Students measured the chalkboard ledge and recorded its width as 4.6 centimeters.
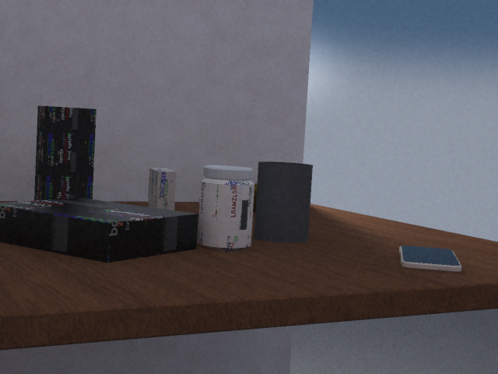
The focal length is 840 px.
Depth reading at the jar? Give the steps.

True size ≈ 6.9 cm
Edge pixels: (199, 207), (252, 210)
Apparent size = sqrt((252 - 199)^2 + (210 - 207)^2) = 53 px
Distance from the camera = focal length * true size / apparent size = 840 * 6.9 / 53 = 109.4 cm
